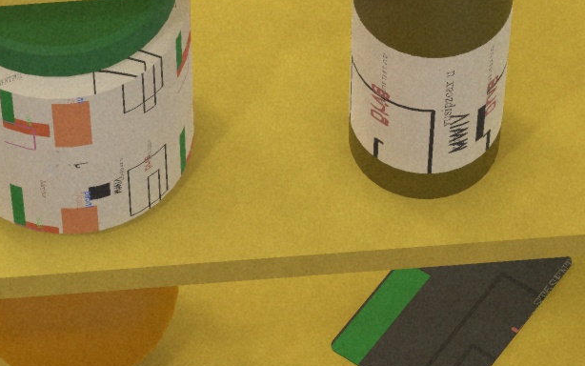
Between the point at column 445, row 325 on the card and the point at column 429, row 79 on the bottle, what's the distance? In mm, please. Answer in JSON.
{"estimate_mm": 228}
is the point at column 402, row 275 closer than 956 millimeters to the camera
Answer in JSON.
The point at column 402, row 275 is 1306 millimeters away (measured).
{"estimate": false}
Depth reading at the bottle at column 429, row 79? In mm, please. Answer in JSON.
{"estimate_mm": 1083}
